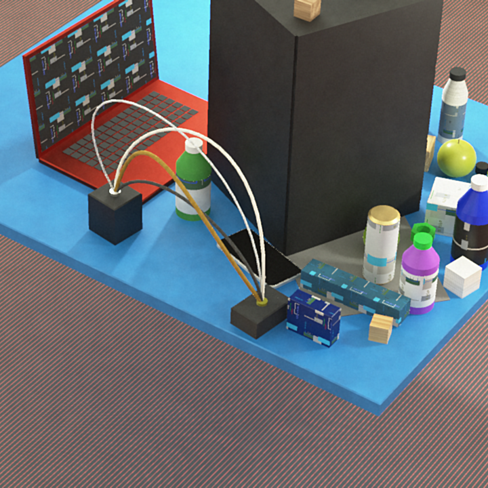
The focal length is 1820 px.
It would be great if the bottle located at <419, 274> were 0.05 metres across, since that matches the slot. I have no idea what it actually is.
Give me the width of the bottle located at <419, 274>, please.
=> About 0.06 metres.
